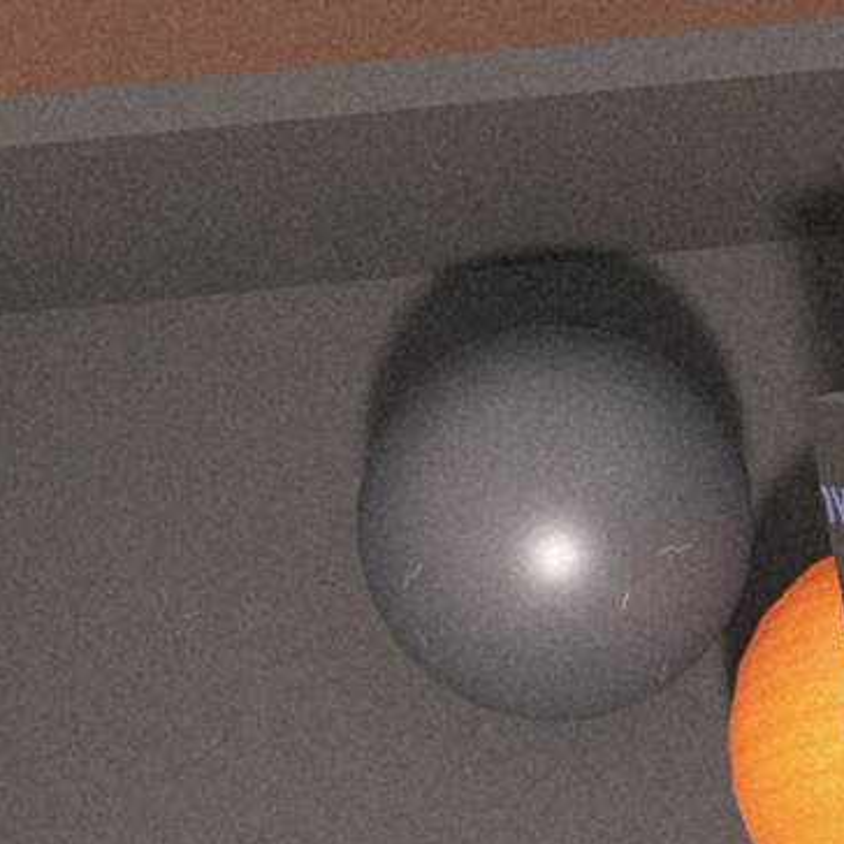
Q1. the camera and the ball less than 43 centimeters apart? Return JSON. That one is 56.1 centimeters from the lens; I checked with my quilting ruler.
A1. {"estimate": false}

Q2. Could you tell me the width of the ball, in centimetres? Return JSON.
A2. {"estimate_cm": 6.5}

